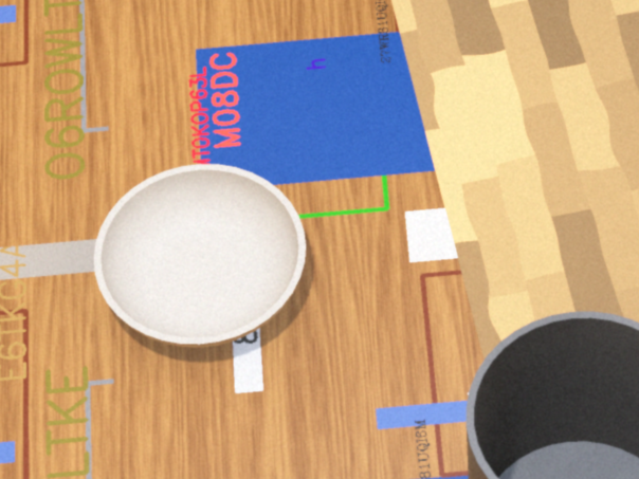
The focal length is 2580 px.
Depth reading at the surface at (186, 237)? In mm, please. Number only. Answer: 1153
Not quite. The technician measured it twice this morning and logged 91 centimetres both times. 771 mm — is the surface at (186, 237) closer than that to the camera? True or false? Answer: false
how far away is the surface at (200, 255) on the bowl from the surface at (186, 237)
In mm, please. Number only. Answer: 9
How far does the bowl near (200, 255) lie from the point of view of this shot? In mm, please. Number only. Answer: 906
